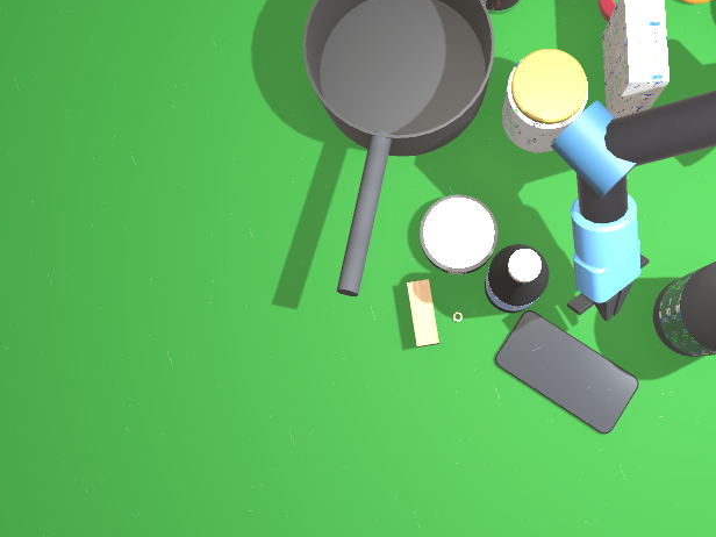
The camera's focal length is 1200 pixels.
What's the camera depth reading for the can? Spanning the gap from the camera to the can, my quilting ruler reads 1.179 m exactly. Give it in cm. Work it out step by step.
Distance ≈ 117.9 cm (from the question)
No estimate is needed, so the answer is 117.9 cm.
